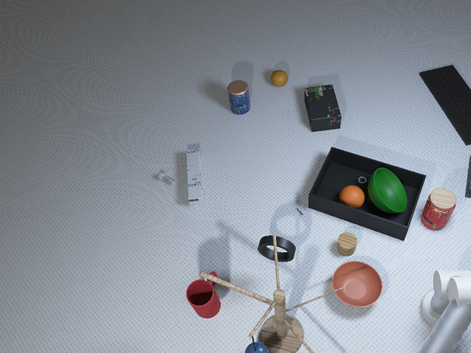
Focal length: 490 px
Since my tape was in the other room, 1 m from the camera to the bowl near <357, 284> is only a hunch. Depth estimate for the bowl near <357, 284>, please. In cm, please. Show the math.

Real size ≈ 13.4 cm
Edges: (332, 284), (382, 284)
Size in pixels = 382 − 332 = 50 px
Depth = focal length × real size / size in pixels = 490 × 13.4 / 50 = 131.3 cm
